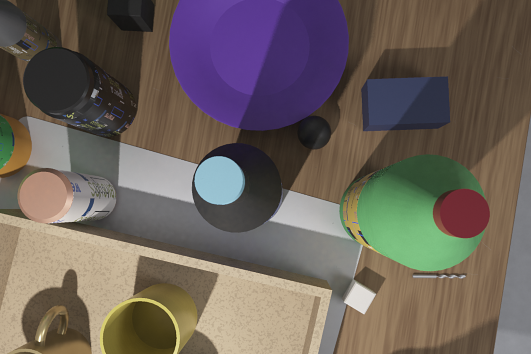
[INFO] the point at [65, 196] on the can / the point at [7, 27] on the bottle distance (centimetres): 19
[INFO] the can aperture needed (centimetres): 5
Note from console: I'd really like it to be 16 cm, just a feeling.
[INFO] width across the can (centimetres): 5
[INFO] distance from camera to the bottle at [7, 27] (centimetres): 52
